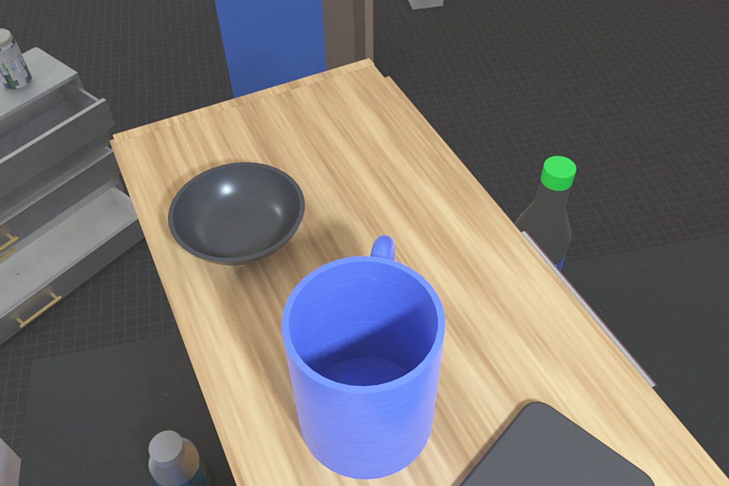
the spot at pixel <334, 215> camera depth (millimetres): 449
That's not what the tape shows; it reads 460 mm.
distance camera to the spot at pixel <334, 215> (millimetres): 460
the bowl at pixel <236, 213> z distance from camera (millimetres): 457
